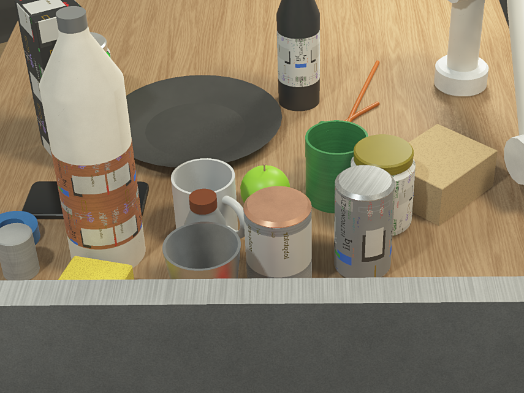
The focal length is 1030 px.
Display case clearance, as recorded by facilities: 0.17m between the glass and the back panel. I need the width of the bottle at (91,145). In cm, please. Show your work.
Depth ≈ 110.3 cm
Edges: (49, 143), (130, 133)
Span in the image = √((130 − 49)² + (143 − 133)²) = 82 px
Physical span = depth × span in the image ÷ focal length = 110.3 × 82 ÷ 1030 = 8.8 cm
